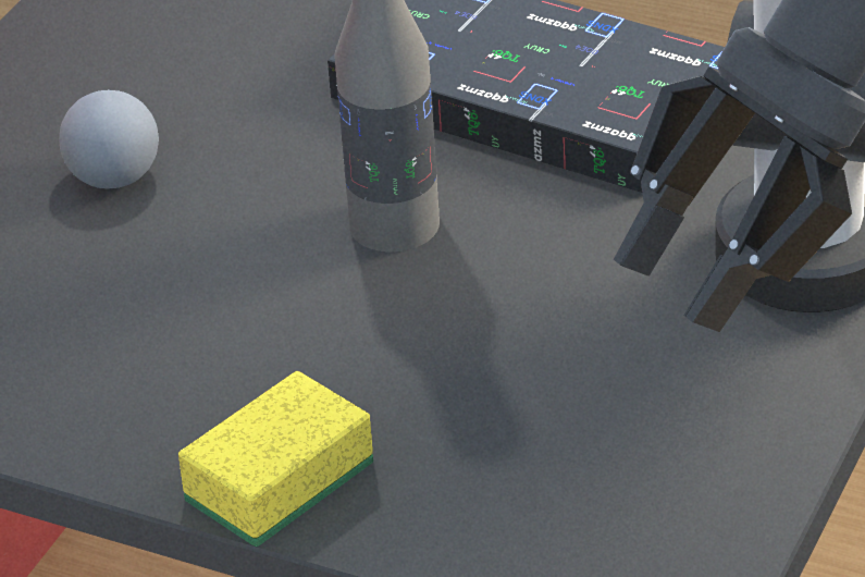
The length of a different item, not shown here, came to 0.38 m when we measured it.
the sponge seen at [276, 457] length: 0.11 m.
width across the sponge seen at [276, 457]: 0.07 m.
